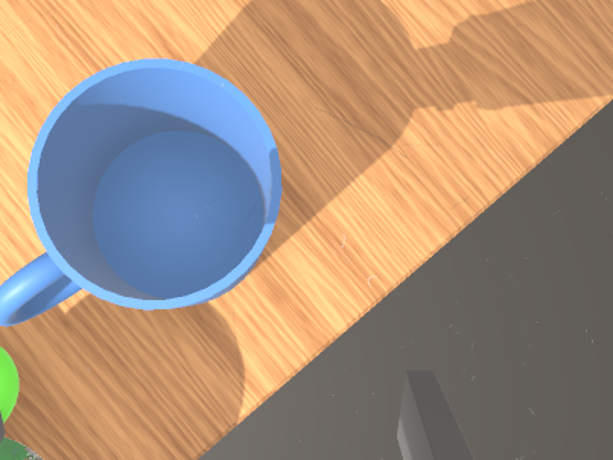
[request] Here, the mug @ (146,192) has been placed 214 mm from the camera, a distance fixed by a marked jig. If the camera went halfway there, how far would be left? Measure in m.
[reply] 0.107m
